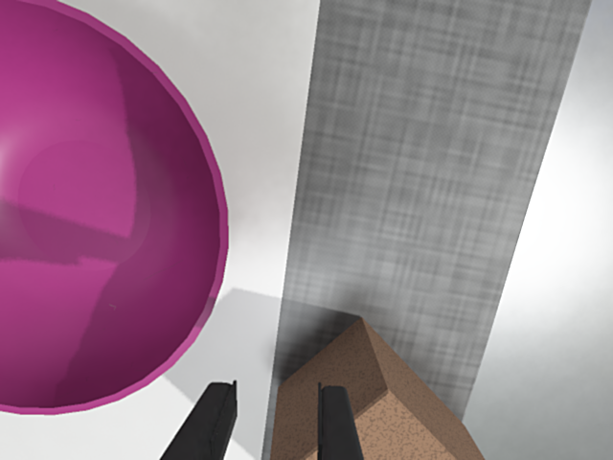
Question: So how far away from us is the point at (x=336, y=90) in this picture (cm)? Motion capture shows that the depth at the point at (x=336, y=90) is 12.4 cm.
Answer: 12.4 centimeters

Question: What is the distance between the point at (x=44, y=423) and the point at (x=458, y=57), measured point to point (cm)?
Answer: 20.3 centimeters

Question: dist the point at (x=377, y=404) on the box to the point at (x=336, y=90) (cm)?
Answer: 9.6 centimeters

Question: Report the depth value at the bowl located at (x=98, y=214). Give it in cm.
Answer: 12.8 centimeters

